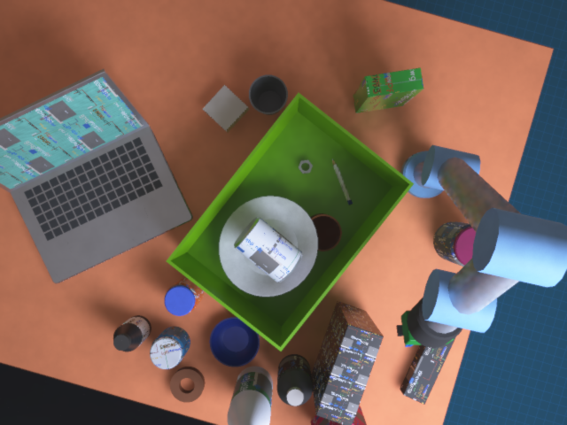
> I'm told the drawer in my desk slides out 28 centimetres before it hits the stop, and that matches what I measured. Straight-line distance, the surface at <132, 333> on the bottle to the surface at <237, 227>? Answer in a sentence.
Measured in 3D, the distance from the surface at <132, 333> on the bottle to the surface at <237, 227> is 28.5 centimetres.
